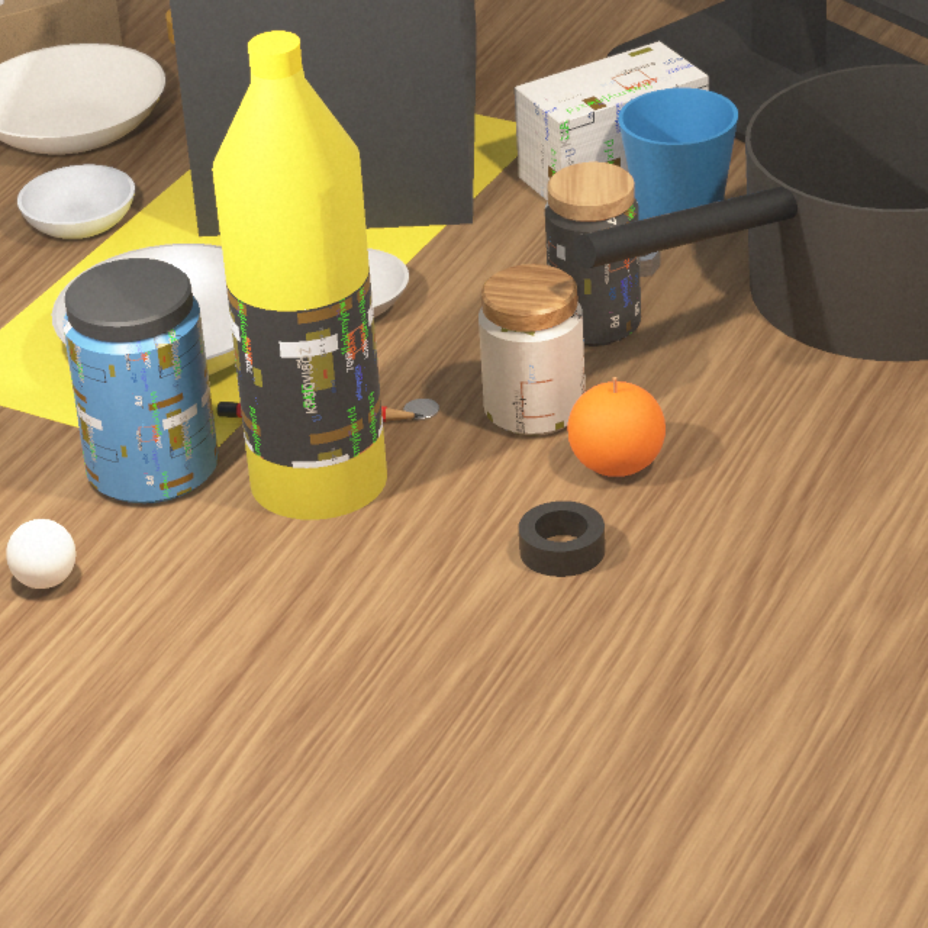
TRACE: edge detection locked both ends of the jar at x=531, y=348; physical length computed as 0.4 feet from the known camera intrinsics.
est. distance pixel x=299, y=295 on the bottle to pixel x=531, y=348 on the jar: 0.7 feet
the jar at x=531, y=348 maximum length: 0.4 feet
